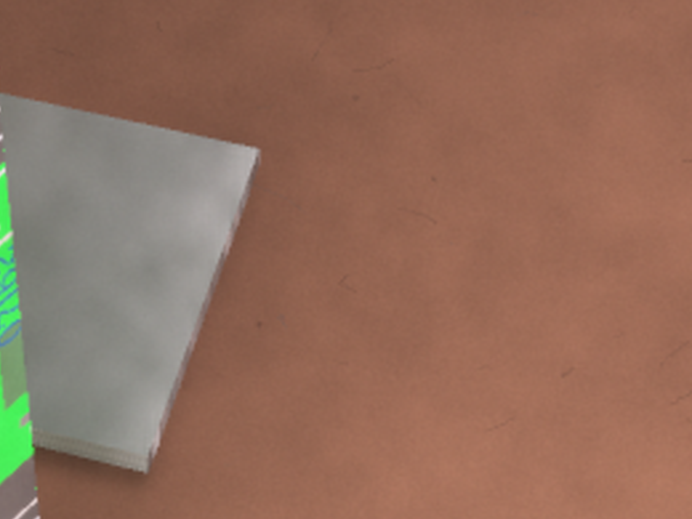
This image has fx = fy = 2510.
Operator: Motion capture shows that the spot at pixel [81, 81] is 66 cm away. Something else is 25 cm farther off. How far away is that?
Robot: 91 cm
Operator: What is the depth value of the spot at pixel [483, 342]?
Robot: approx. 61 cm
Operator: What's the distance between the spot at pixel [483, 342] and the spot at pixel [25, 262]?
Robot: approx. 11 cm
